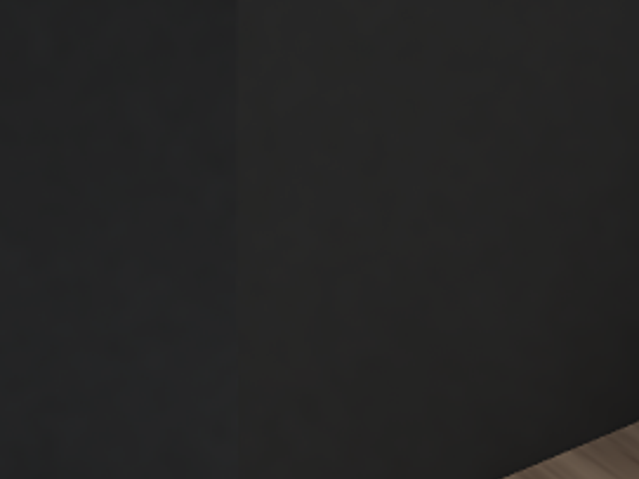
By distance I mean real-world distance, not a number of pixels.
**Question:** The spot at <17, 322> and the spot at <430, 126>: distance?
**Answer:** 93 millimeters

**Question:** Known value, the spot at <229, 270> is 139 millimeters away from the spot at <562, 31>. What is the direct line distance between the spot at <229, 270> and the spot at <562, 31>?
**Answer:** 139 millimeters

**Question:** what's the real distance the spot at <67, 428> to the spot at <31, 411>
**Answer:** 10 millimeters

